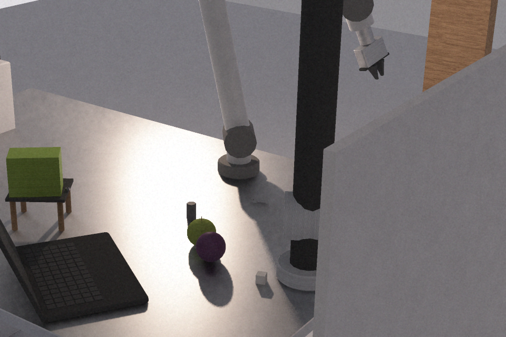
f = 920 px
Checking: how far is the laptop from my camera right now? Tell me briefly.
194 cm, roughly.
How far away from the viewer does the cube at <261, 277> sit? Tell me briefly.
About 194 cm.
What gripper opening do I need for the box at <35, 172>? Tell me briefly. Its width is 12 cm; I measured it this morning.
According to the information above, 12 cm.
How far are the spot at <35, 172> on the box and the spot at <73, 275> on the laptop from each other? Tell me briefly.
29 cm
